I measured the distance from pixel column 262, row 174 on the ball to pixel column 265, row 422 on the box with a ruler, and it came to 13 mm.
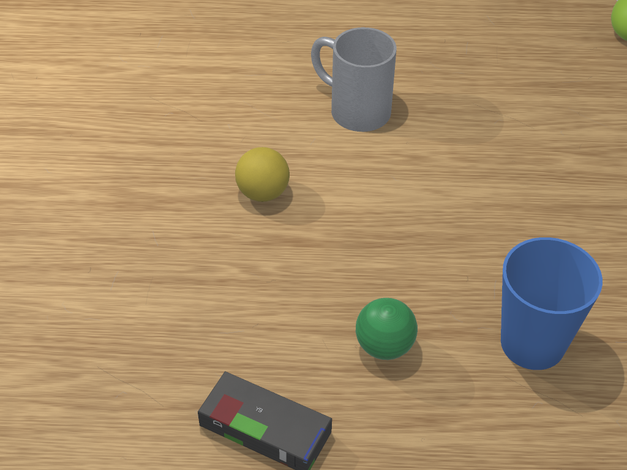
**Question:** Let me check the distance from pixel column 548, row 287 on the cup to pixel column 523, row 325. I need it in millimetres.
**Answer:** 74 mm.

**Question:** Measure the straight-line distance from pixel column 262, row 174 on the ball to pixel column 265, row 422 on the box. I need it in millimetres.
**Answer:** It looks closer to 275 mm, so I'd double-check that 13 mm.

